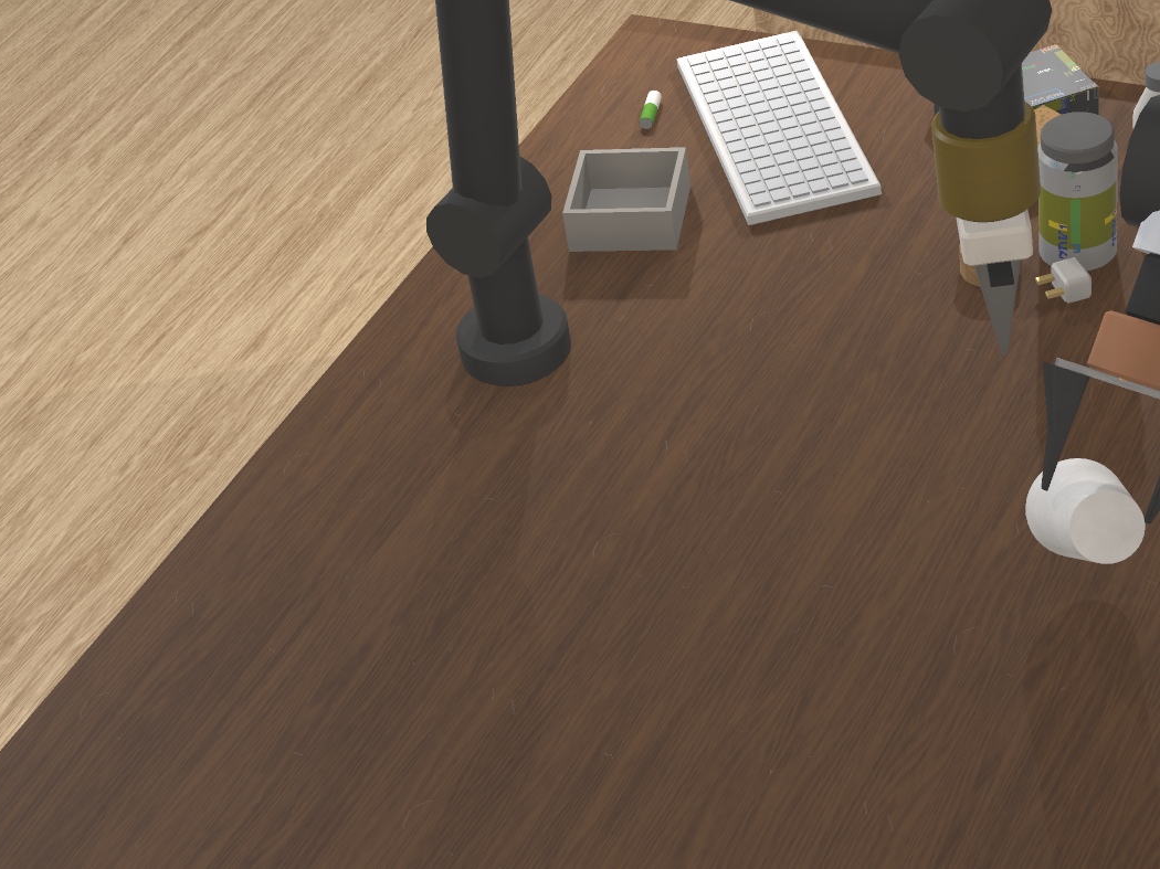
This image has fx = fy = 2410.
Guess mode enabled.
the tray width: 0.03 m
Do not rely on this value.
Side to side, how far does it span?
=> 0.12 m
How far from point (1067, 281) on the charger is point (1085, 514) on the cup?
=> 0.41 m
